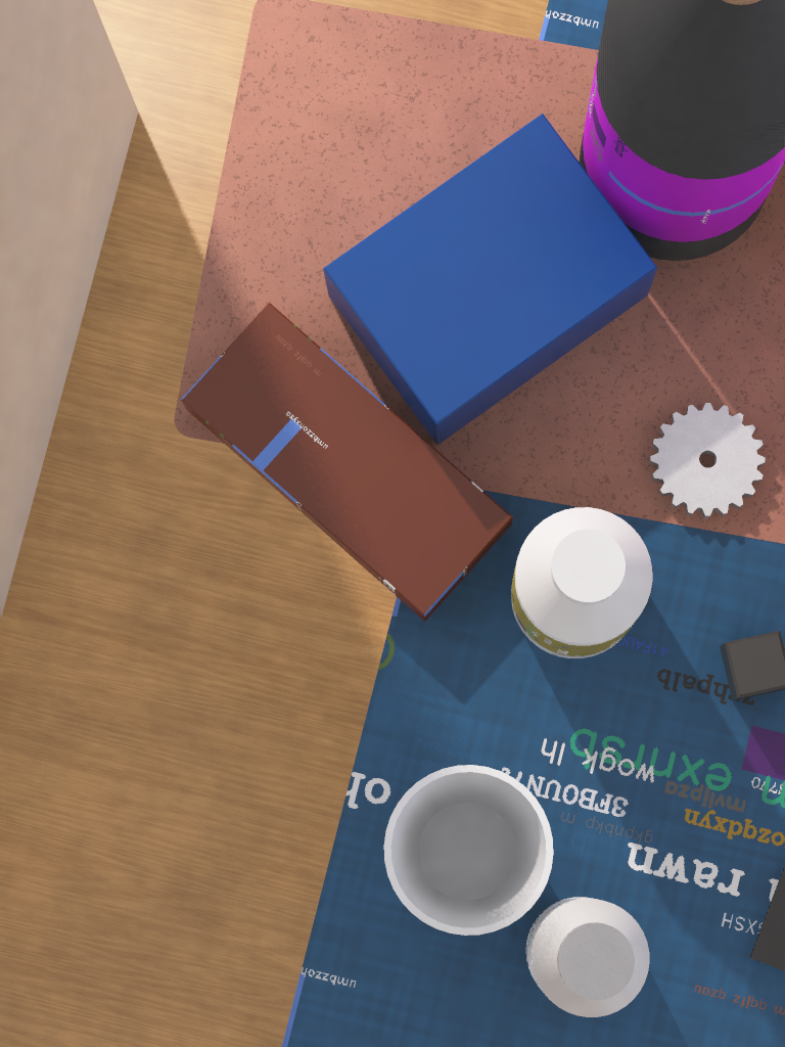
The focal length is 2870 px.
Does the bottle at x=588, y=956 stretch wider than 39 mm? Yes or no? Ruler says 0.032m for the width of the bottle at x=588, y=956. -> no
